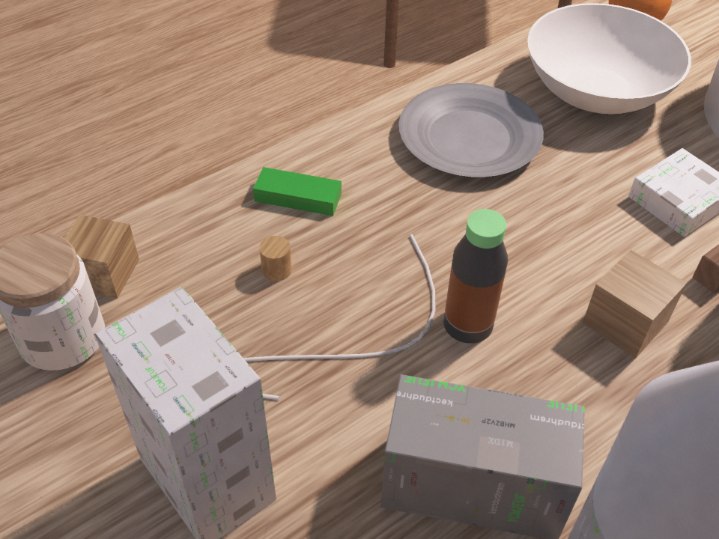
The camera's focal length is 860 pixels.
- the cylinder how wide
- In reality, the cylinder is 26mm wide.
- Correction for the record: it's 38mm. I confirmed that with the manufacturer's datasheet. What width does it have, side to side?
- For the cylinder, the width is 38mm.
